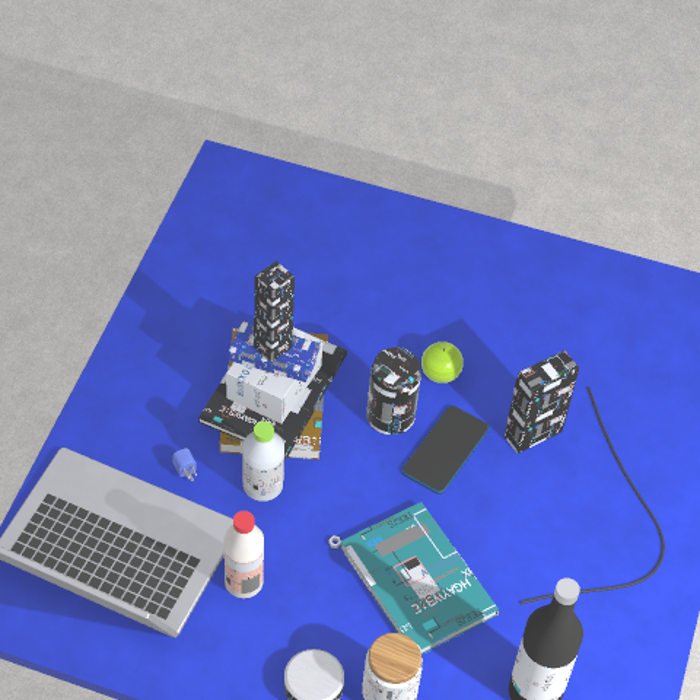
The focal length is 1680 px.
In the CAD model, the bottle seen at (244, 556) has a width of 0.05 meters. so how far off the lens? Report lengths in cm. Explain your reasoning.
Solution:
Real span: about 5.0 cm (from the question)
Edges: (225, 554), (263, 554)
Apparent span = 263 - 225 = 38 px
Distance = focal length * real span / apparent span = 1680 * 5.0 / 38 = 221.1 cm
